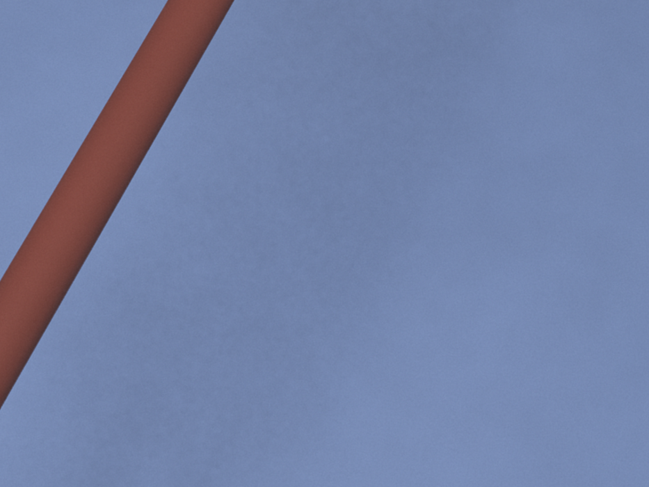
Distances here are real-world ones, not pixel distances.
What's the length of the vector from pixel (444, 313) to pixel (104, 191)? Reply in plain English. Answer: About 21.3 cm, straight-line.
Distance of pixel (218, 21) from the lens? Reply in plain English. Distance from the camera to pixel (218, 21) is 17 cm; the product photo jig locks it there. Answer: The camera is 17 cm from pixel (218, 21).
